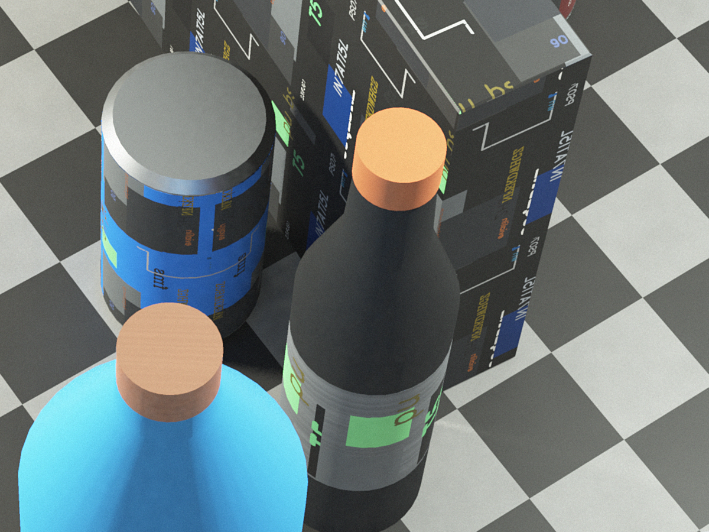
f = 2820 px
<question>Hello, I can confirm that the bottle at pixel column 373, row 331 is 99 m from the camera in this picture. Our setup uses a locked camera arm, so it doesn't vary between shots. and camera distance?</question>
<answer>That 99 m doesn't fit this picture. I'd estimate 98.8 cm.</answer>
